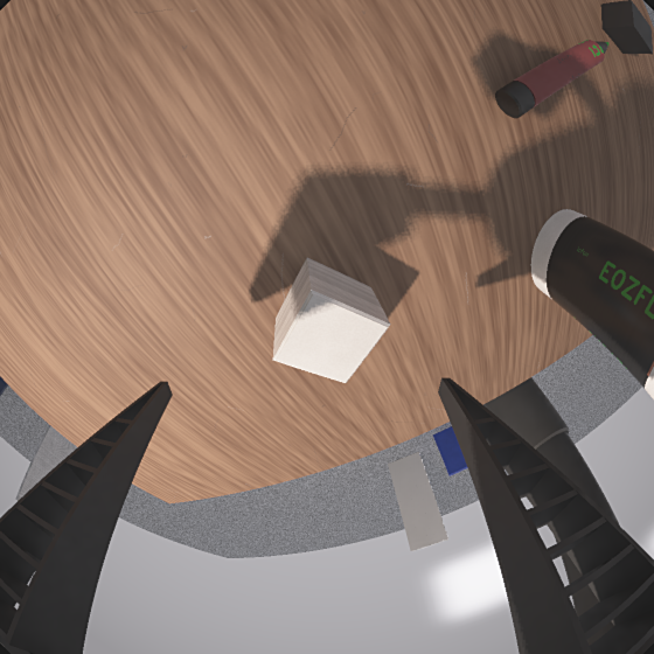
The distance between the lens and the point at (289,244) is 12.4 centimetres.
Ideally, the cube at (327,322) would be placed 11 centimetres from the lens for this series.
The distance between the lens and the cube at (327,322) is 10.7 centimetres.
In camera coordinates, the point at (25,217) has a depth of 8.7 centimetres.
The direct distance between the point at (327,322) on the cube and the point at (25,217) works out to 18.6 centimetres.
